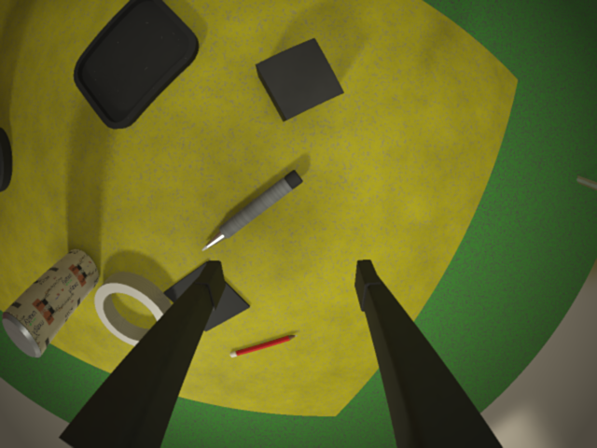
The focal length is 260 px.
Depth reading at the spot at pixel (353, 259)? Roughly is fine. 10 in
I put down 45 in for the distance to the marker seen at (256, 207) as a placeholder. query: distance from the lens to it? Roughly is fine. 9 in
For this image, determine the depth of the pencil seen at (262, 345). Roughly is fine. 12 in
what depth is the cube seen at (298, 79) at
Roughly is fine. 6 in
